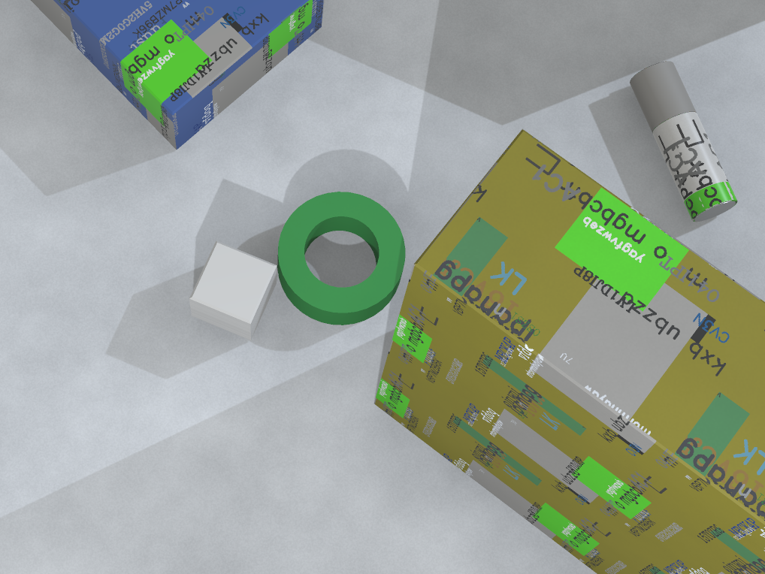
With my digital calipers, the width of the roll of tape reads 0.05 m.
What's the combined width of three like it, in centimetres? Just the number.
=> 15
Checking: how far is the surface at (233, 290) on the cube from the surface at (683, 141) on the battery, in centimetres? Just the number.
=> 19.5
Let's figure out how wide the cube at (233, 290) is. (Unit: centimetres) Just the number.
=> 2.8
